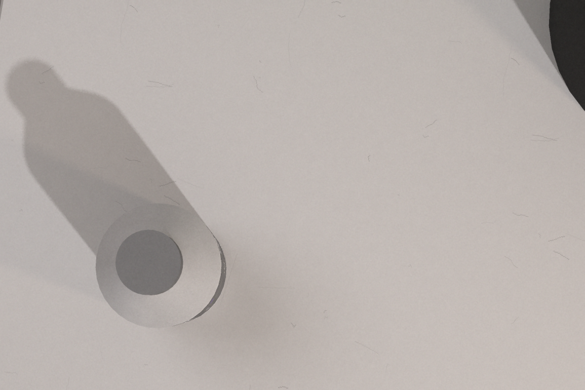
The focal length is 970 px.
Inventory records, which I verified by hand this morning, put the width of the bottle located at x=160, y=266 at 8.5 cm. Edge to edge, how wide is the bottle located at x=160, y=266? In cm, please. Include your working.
Physical span = 8.5 cm (as stated)
There's nothing to calculate: the width is 8.5 cm.
